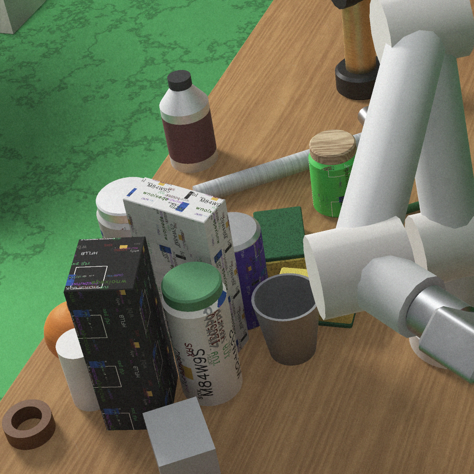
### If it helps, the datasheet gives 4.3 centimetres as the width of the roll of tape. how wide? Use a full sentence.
The roll of tape has a width of 4.3 centimetres.

